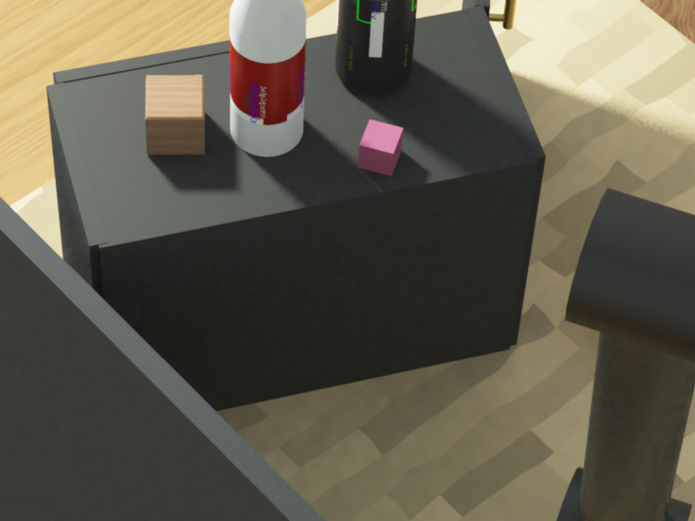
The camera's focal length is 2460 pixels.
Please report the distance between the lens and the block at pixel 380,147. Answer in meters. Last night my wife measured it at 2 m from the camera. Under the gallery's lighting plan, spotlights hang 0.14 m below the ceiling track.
2 m

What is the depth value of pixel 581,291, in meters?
roughly 1.48 m

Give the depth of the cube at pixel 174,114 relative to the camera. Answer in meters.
roughly 1.99 m

